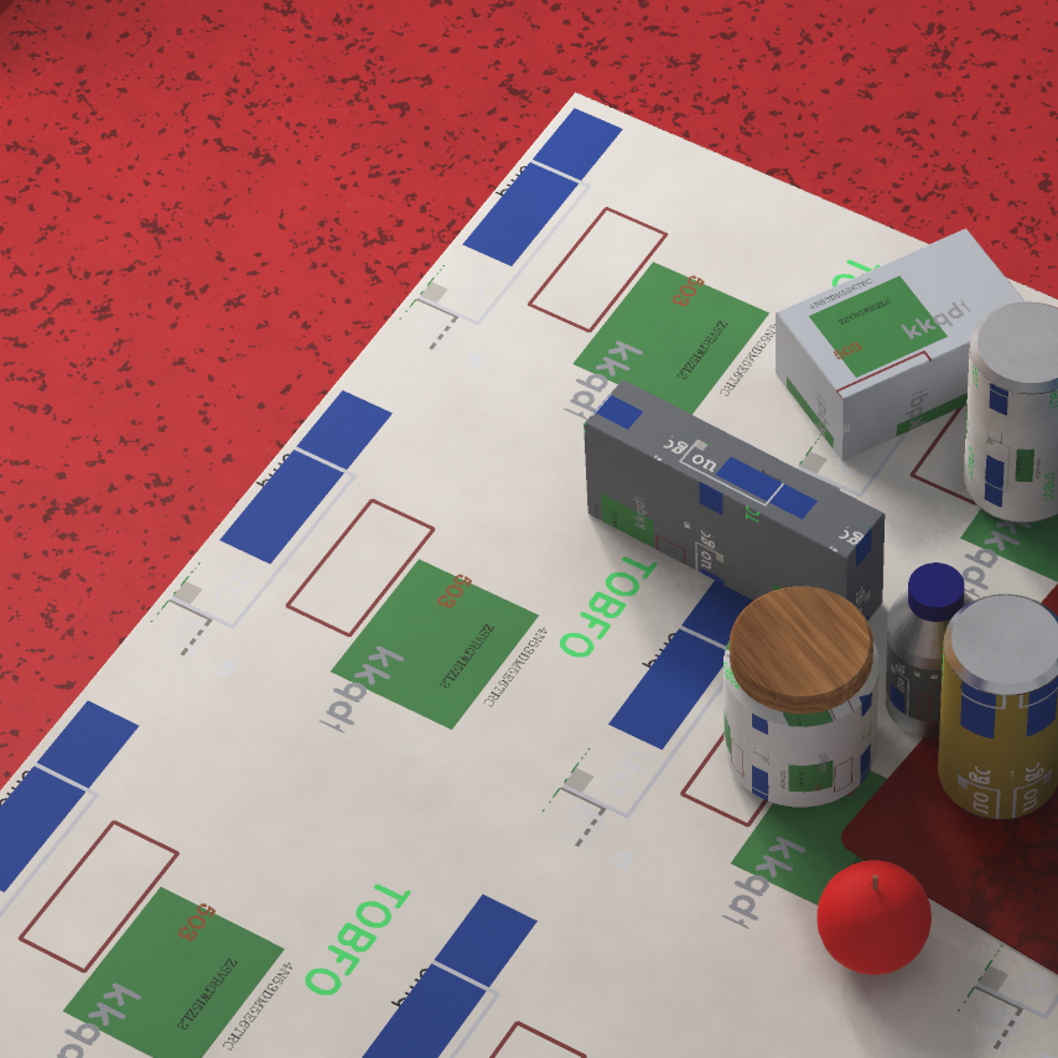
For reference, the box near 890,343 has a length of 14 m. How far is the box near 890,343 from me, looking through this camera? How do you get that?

14 m can't be right, so I'll go by the picture.
Real size ≈ 14.1 cm
Edges: (792, 394), (1016, 292)
Apparent size = √((1016 − 792)² + (394 − 292)²) = 246 px
Focal length ≈ 5030 px
Distance from the camera = focal length × real size / apparent size = 5030 × 14.1 / 246 = 288.3 cm
